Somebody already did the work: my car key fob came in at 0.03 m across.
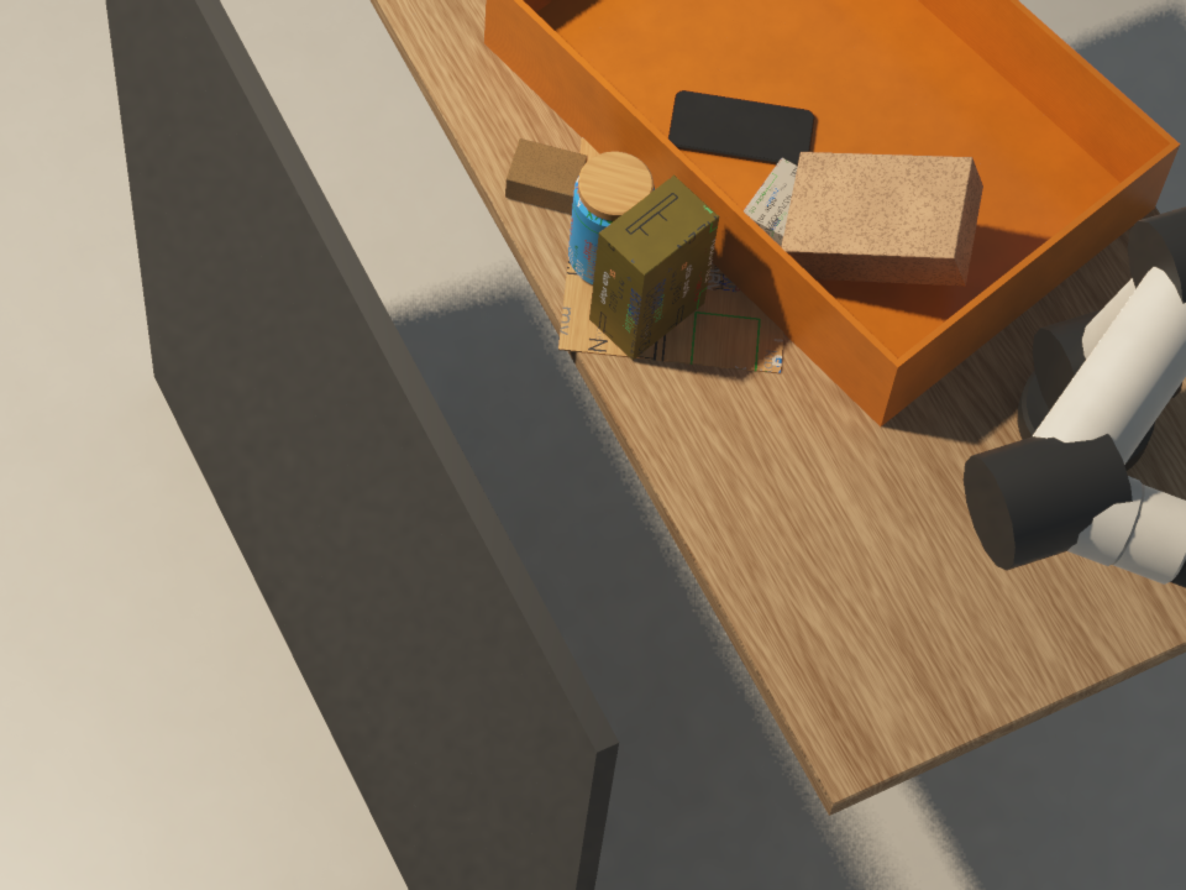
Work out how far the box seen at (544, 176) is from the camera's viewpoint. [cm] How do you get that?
Physical size: about 6.8 cm
Opposite edges: (510, 167), (575, 183)
Size in the image = sqrt((575 - 510)^2 + (183 - 167)^2) = 67 px
Focal length: about 3190 px
Depth = focal length * physical size / size in the image = 3190 * 6.8 / 67 = 323.8 cm
